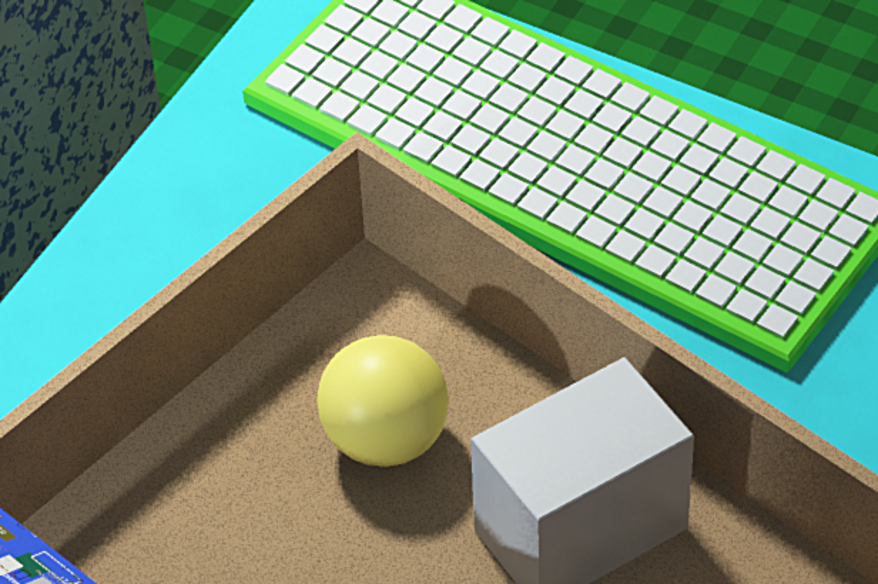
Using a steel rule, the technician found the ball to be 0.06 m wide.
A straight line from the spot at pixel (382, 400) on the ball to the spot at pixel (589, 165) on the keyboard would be 0.21 m long.
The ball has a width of 0.06 m.
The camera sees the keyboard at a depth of 1.46 m.
